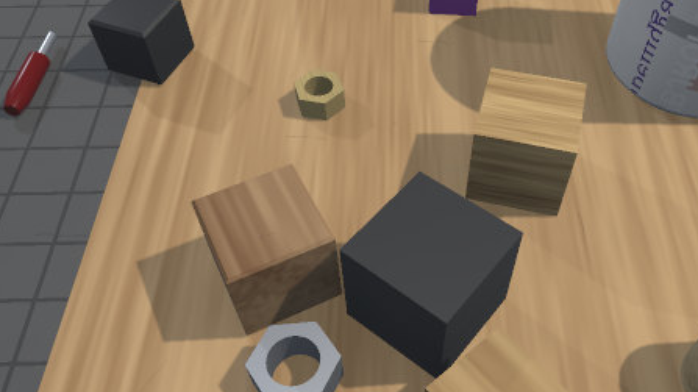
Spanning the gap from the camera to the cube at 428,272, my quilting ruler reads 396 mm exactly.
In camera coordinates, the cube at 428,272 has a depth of 396 mm.
